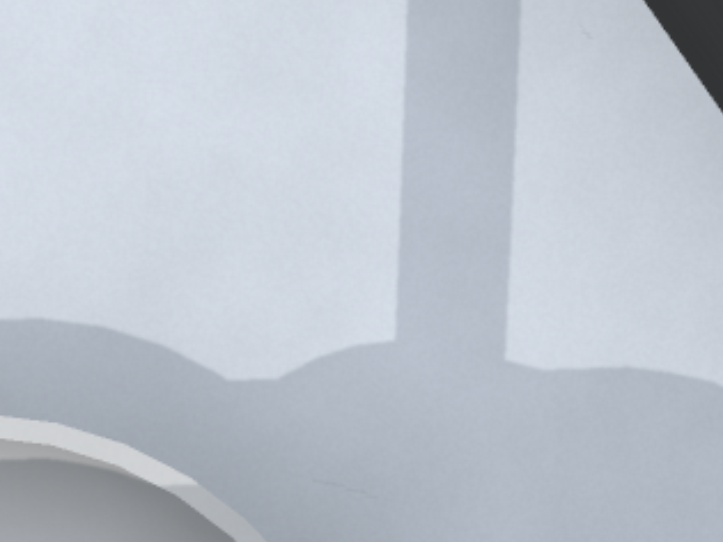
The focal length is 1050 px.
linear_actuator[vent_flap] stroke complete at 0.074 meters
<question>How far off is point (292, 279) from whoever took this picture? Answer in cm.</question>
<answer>It's about 16.3 cm away.</answer>
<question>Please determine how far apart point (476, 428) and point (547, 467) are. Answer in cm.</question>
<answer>approx 1.3 cm</answer>
